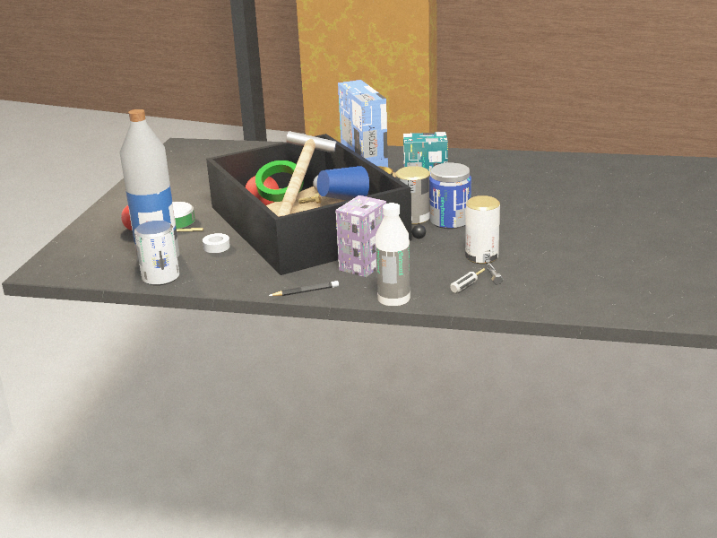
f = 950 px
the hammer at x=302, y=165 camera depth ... 6.7 feet
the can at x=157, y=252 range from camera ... 6 feet
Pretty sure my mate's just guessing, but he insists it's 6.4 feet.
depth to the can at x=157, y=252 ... 6 feet
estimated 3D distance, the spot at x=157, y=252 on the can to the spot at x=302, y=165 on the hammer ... 1.3 feet
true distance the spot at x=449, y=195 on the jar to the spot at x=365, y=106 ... 1 foot
